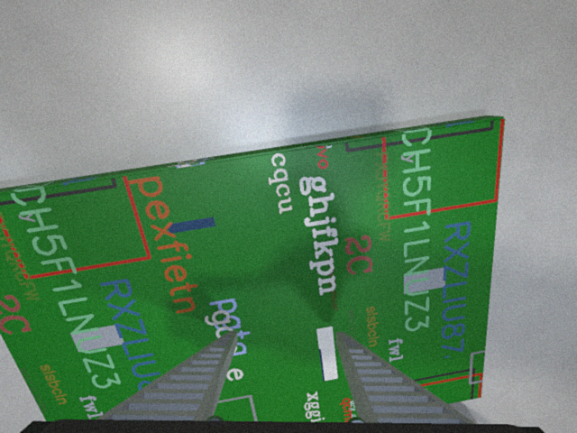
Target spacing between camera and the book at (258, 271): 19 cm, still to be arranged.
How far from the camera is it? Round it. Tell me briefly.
The book at (258, 271) is at a depth of 16 cm.

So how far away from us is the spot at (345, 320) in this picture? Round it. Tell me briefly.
The spot at (345, 320) sits 18 cm from the camera.

